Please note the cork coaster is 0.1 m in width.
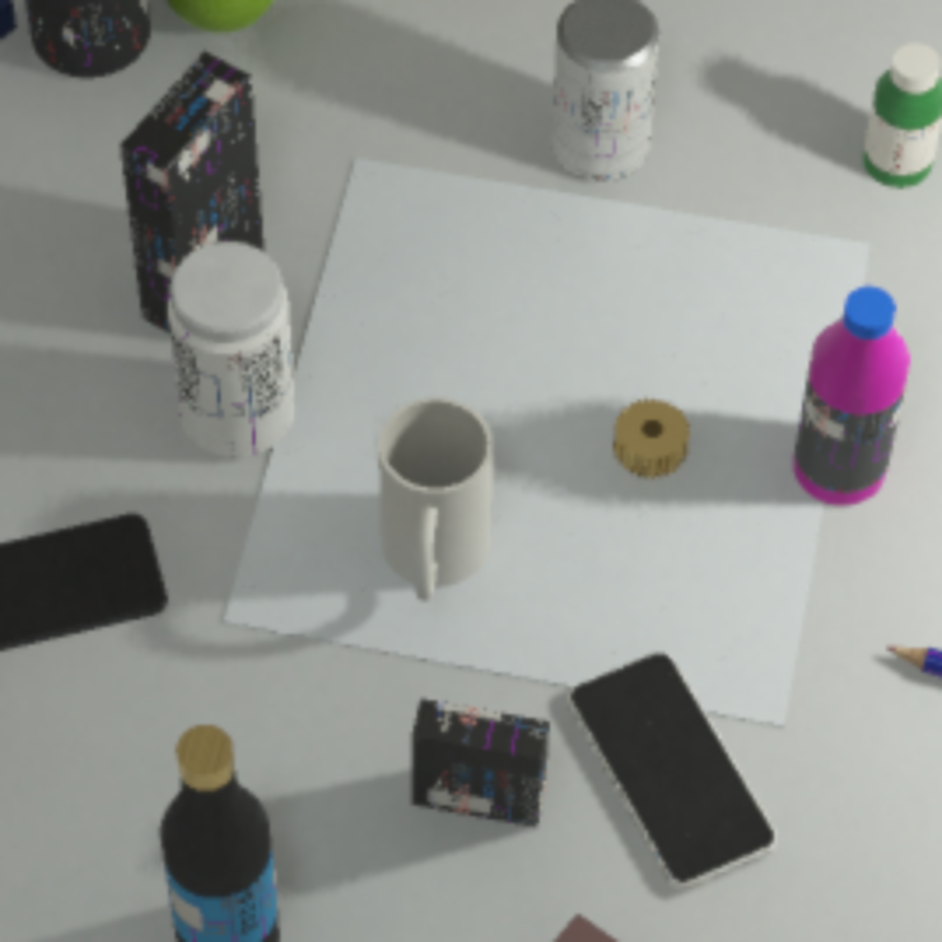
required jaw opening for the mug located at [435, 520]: 0.06 m
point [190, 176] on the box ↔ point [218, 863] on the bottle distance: 0.46 m
